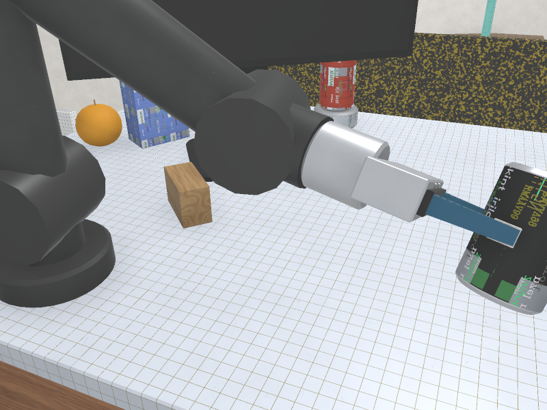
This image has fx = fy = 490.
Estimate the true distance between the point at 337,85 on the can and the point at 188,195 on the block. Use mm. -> Around 416 mm, point to point.
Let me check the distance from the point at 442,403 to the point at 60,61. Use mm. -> It's about 3116 mm.
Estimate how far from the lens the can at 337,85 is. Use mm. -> The camera is 900 mm from the can at 337,85.
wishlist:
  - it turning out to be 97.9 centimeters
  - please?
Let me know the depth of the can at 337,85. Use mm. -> Close to 900 mm.
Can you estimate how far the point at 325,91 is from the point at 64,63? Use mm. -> About 448 mm apart.
